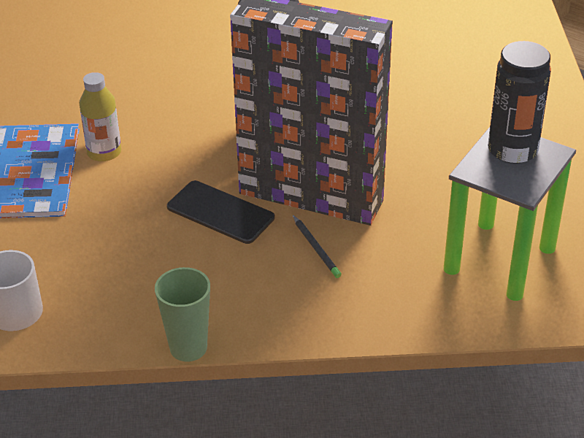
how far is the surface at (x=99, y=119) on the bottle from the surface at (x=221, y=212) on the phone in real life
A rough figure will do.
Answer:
~0.2 m
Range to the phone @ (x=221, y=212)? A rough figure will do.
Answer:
~1.8 m
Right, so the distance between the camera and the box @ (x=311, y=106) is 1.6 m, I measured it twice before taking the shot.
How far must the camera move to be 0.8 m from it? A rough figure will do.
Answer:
0.8 m
